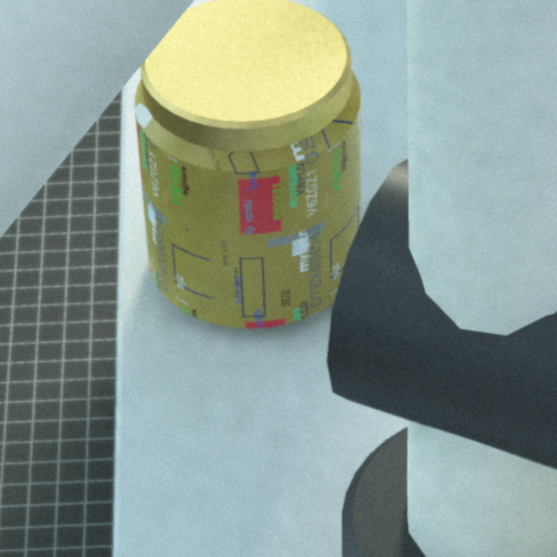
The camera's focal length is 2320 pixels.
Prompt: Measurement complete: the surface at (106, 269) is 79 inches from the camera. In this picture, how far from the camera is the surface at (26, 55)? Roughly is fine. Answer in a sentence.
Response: The depth is 16 inches.

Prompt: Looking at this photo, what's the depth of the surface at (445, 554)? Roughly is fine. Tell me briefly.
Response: 31 inches from the camera.

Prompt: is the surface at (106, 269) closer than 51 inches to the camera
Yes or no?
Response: no

